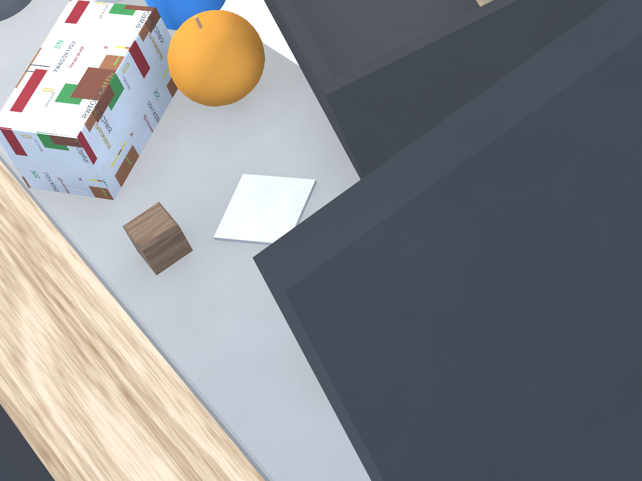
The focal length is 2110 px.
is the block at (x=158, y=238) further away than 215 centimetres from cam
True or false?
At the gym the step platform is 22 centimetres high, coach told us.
false
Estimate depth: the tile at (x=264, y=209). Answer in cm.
142 centimetres
